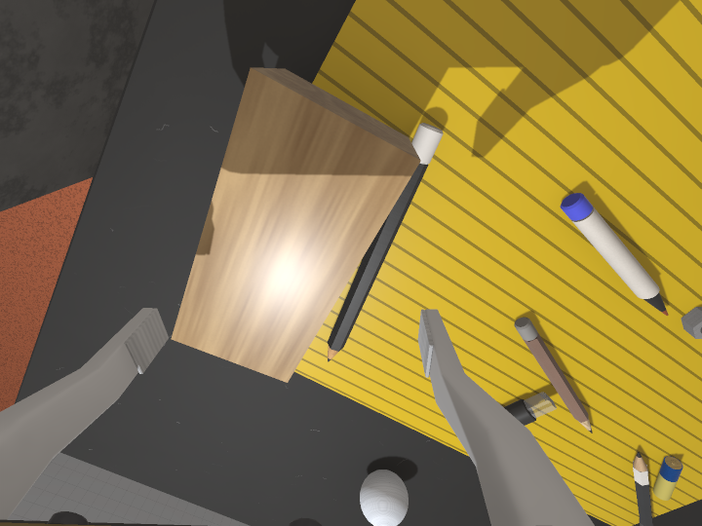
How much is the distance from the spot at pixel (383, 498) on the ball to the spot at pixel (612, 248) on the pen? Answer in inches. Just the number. 9.2
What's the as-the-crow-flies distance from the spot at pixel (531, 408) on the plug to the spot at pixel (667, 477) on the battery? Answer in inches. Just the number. 5.5
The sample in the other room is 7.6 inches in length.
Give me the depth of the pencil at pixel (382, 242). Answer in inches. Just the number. 6.4
